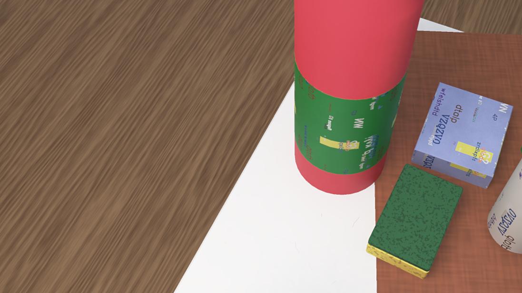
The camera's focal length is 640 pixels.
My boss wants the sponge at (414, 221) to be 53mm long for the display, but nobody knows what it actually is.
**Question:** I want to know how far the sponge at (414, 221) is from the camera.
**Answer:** 552mm

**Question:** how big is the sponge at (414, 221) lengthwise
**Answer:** 89mm

